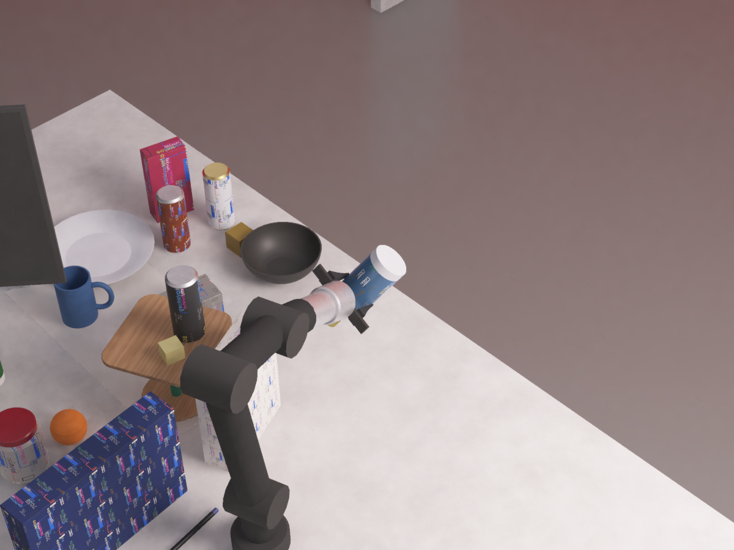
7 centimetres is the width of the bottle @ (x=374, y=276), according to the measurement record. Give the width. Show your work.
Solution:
True size ≈ 7.0 cm (as stated)
Answer: 7.0 cm
